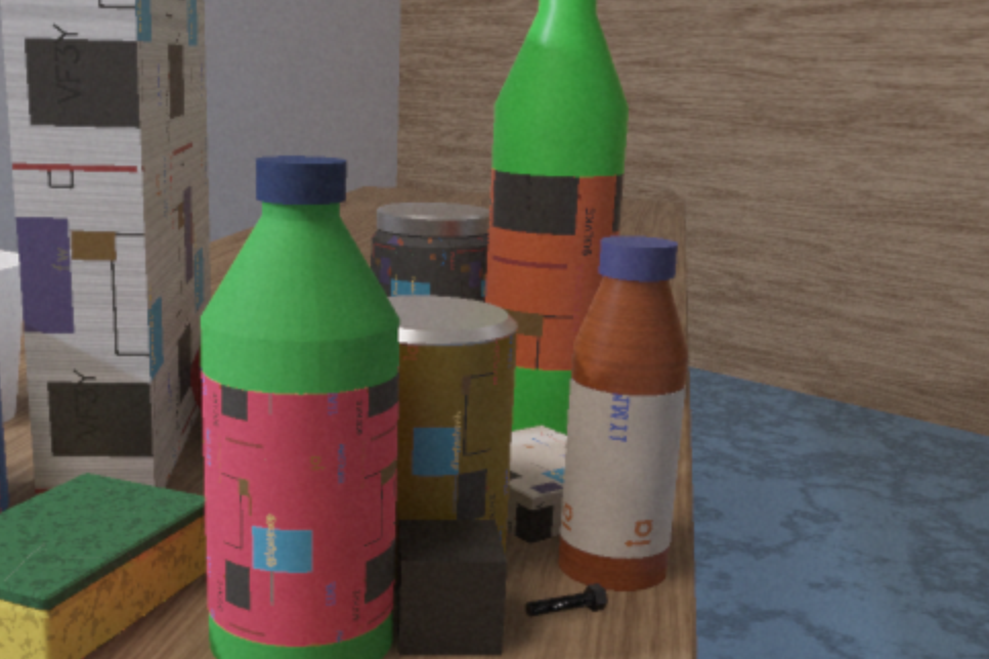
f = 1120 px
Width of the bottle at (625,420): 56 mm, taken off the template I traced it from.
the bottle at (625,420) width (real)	56 mm
